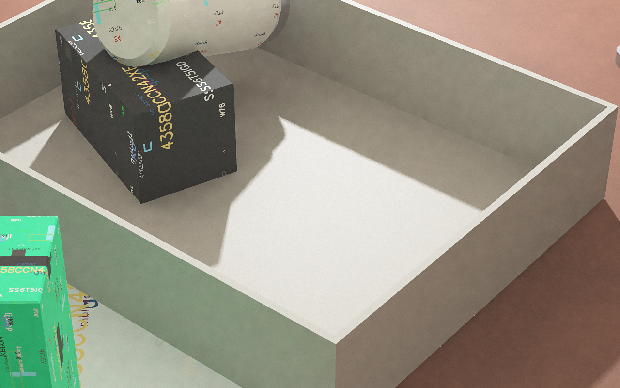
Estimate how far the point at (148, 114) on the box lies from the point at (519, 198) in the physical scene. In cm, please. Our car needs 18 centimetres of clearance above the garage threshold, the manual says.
25 centimetres.

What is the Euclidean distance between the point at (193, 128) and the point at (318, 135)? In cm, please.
11.7 centimetres.

